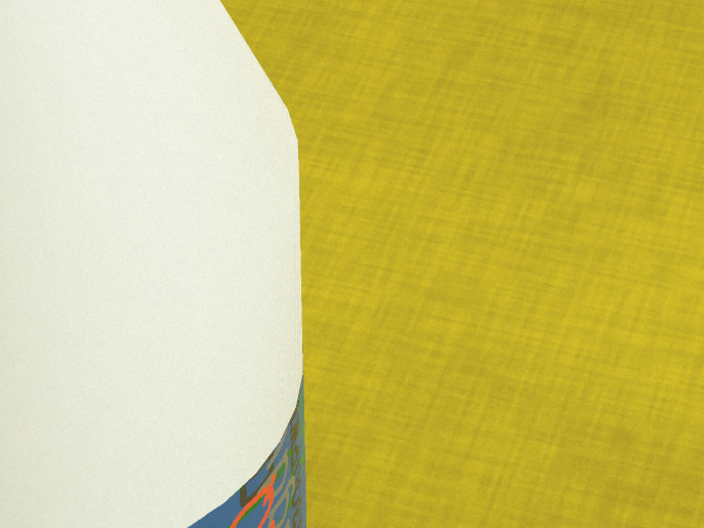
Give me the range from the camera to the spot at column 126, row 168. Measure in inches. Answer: 11.9 inches.
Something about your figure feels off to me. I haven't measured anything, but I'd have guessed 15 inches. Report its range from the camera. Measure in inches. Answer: It's 11.9 inches away.
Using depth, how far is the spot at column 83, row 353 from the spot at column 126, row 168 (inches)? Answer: 0.9 inches or so.
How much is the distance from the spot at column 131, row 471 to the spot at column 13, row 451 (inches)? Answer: approx 0.6 inches
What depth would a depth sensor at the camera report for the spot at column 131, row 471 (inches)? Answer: Its depth is about 12.7 inches.
